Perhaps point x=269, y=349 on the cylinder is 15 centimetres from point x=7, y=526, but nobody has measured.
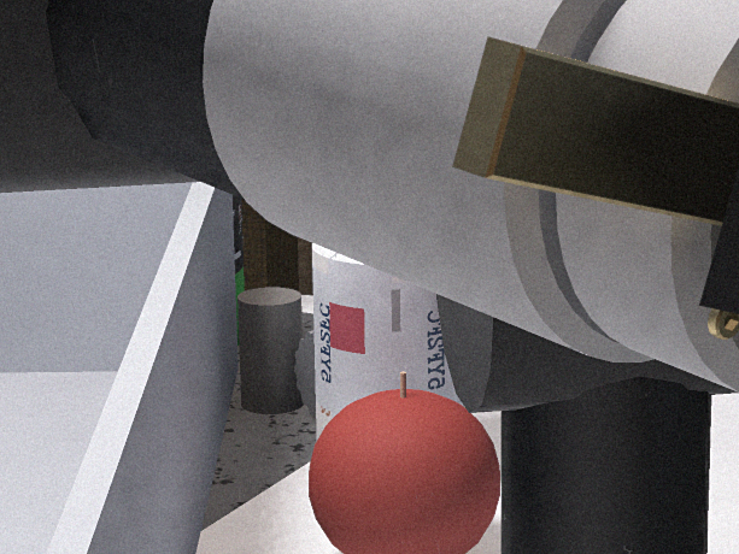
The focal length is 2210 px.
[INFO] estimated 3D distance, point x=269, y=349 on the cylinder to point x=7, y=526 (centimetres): 18
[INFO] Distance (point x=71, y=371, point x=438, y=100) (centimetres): 87
